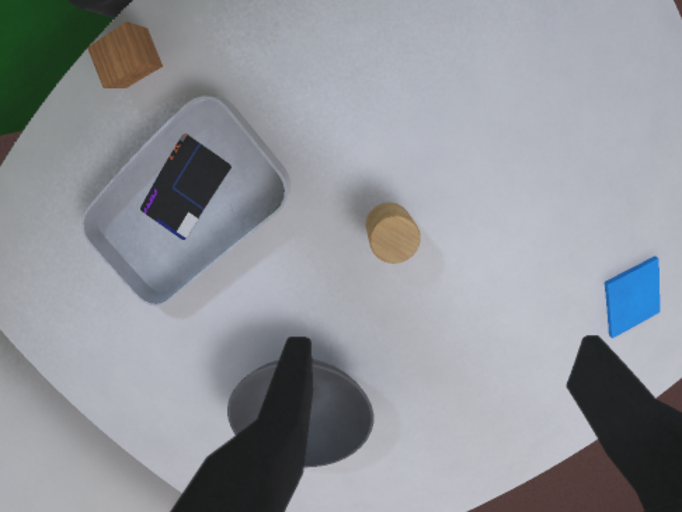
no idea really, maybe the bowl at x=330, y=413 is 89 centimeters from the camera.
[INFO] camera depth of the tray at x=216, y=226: 36.1 centimeters
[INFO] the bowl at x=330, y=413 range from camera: 43.9 centimeters
